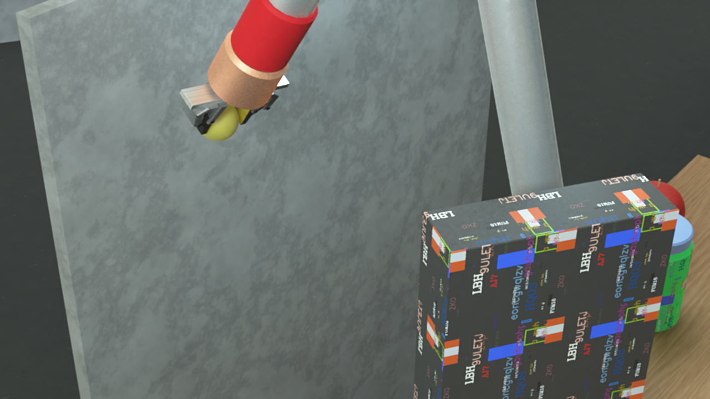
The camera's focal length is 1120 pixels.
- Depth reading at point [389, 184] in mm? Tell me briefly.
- Roughly 1626 mm.
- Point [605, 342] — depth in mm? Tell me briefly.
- That's 951 mm.
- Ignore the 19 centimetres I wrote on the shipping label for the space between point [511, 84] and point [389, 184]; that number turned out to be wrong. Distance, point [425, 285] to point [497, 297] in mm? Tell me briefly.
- The distance is about 63 mm.
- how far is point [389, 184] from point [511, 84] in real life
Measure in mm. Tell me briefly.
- It comes to 689 mm.
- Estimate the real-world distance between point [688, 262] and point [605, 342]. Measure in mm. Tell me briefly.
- Straight line: 297 mm.
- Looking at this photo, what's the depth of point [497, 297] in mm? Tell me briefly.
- Point [497, 297] sits about 883 mm away.
